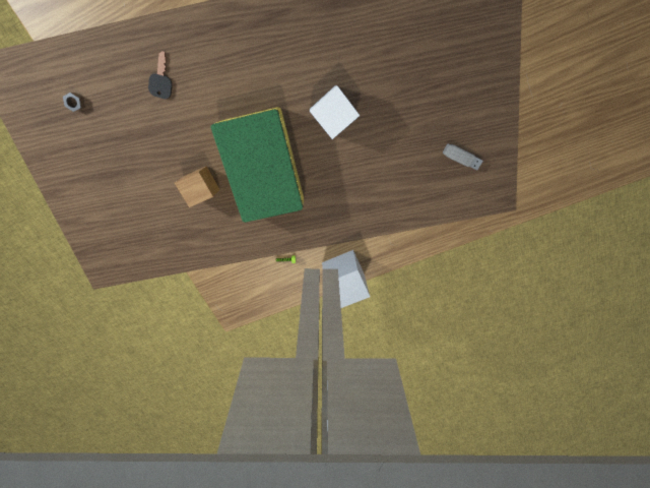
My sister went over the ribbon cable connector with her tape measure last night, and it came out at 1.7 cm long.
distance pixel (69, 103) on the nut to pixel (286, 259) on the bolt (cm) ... 28.5
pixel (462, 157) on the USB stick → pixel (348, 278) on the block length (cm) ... 18.6
